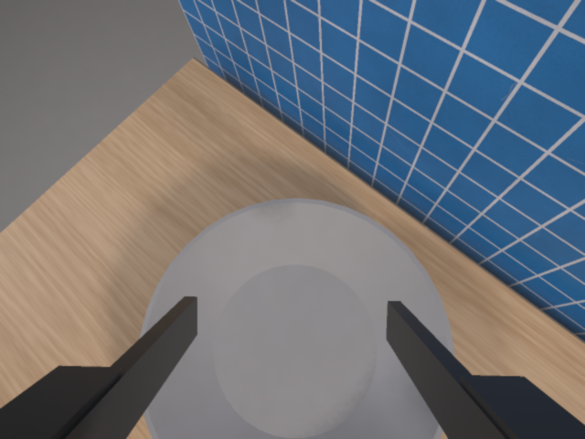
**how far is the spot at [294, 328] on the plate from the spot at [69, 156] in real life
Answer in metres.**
About 1.288 m.

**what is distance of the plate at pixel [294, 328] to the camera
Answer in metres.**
It's 0.228 m away.

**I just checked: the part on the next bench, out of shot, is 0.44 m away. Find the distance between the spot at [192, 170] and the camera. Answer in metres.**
The spot at [192, 170] sits about 0.276 m away.

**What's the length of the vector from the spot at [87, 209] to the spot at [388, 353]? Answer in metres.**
Estimated: 0.227 m.

